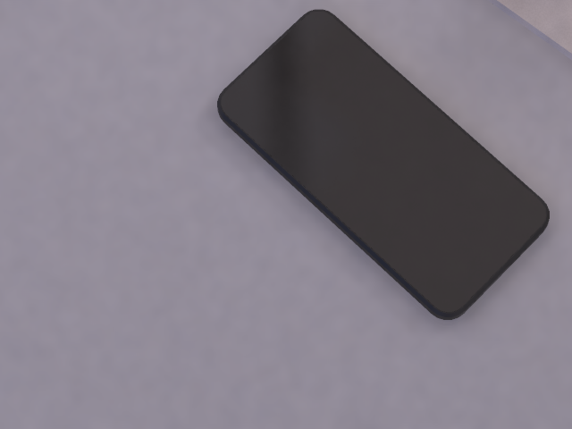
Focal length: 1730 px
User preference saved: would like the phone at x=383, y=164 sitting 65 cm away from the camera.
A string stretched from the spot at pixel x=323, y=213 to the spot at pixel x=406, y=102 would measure 6.6 cm.
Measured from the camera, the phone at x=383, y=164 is 80.3 cm away.
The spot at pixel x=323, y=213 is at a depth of 80 cm.
